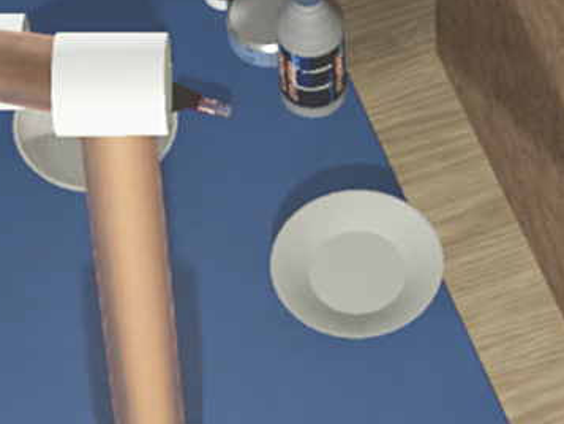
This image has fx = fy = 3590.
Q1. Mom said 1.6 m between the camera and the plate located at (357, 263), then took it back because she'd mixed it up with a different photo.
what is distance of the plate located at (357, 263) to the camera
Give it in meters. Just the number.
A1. 3.38

